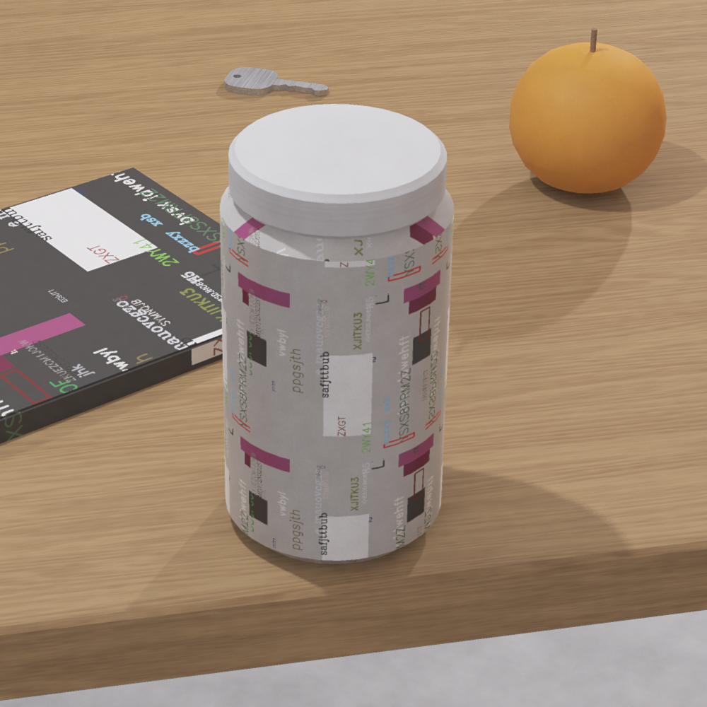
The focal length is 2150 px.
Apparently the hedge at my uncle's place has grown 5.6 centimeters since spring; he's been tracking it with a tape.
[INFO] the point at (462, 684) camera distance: 198.8 centimeters
